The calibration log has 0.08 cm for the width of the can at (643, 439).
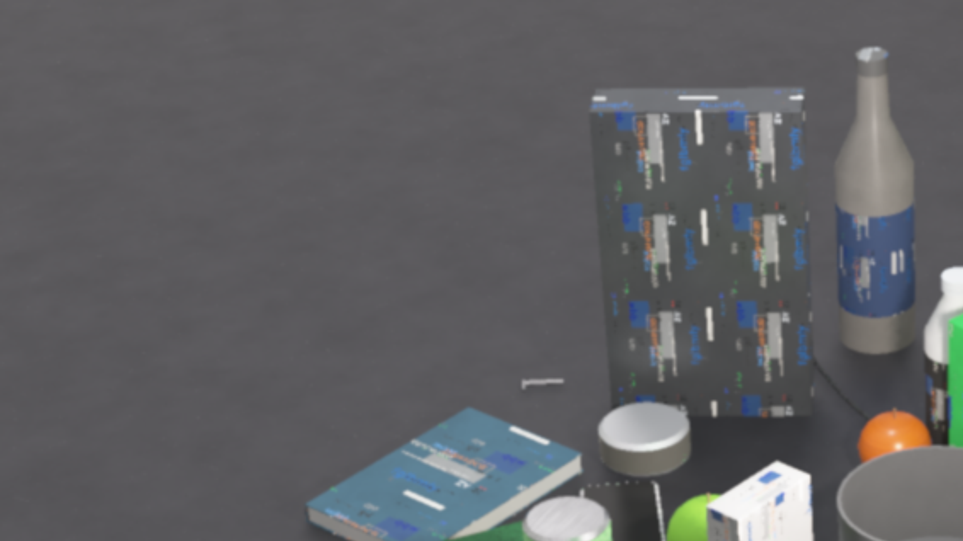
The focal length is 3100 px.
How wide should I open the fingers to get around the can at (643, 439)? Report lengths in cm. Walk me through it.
0.08 cm can't be right, so I'll go by the picture.
Depth ≈ 287.7 cm
Edge pixels: (599, 439), (689, 439)
Apparent size = 689 - 599 = 90 px
Physical size = depth * apparent size / focal length = 287.7 * 90 / 3100 = 8.4 cm
